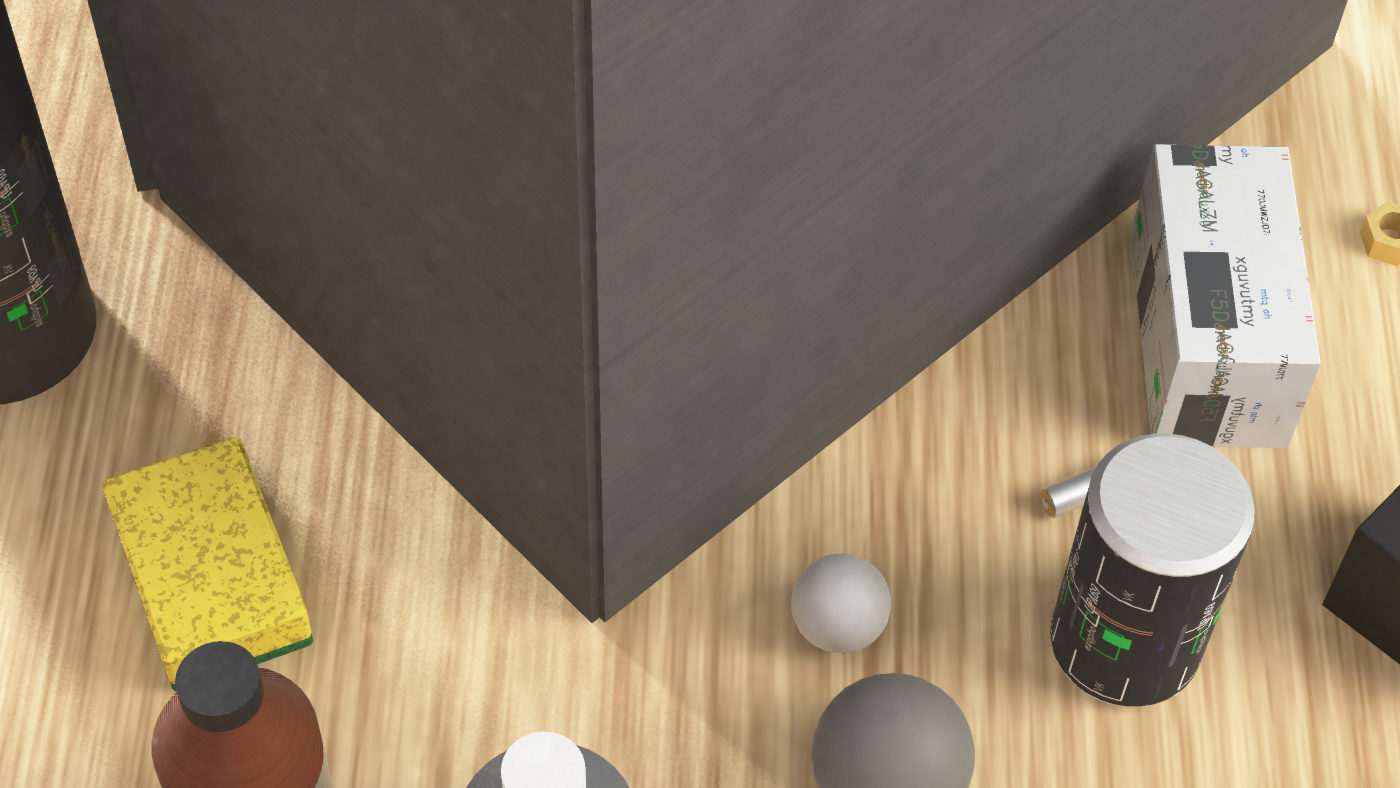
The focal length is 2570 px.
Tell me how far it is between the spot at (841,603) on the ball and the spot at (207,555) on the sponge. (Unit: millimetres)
272 mm
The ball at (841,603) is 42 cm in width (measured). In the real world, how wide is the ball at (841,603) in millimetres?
About 42 mm, going by the photo. Is 42 cm a typo?
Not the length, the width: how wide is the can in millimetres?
65 mm
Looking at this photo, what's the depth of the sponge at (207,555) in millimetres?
1099 mm
